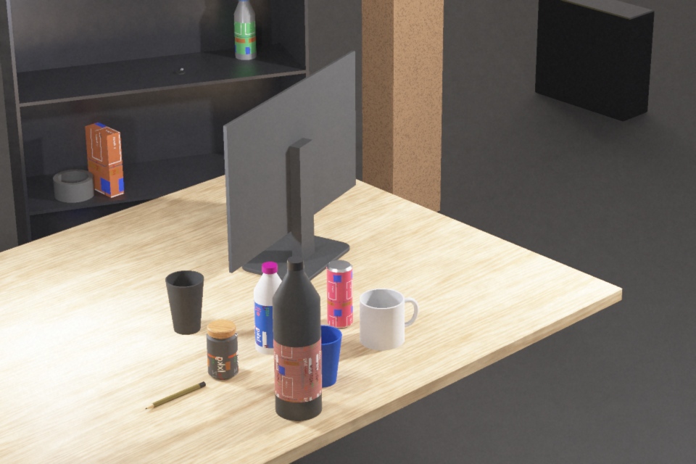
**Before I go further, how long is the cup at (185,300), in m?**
That's around 0.13 m.

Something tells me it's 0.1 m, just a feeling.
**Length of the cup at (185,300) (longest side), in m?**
I'd say 0.13 m.

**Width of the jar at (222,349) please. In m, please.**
My estimate is 0.06 m.

